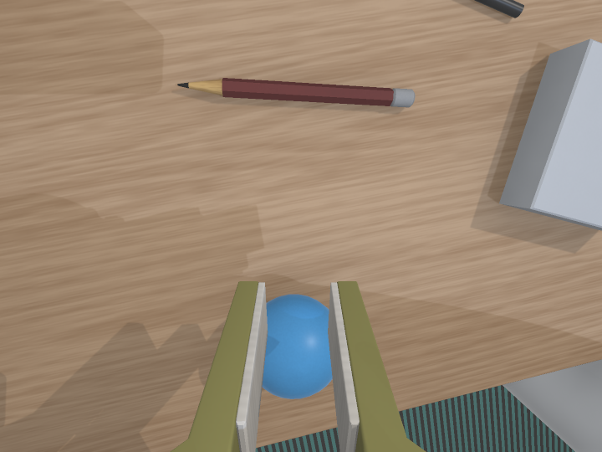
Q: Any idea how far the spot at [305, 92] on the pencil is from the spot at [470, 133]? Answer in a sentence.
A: The 3D distance between the spot at [305, 92] on the pencil and the spot at [470, 133] comes to 8.3 centimetres.
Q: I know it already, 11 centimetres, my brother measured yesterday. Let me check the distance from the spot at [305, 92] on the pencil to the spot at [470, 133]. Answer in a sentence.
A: Measured point to point, the spot at [305, 92] on the pencil and the spot at [470, 133] are 11 centimetres apart.
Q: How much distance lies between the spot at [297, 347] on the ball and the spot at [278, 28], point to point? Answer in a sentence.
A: Measured in 3D, the distance from the spot at [297, 347] on the ball to the spot at [278, 28] is 17.5 centimetres.
